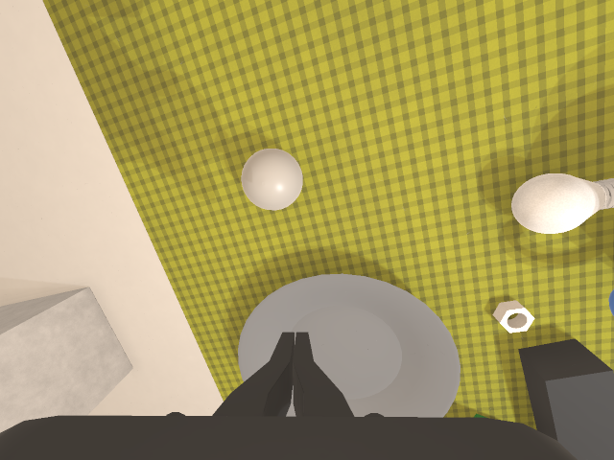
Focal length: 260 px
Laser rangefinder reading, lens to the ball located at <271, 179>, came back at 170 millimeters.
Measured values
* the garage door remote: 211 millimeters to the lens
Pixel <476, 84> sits 175 millimeters from the camera.
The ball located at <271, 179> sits 170 millimeters from the camera.
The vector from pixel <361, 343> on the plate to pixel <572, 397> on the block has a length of 156 millimeters.
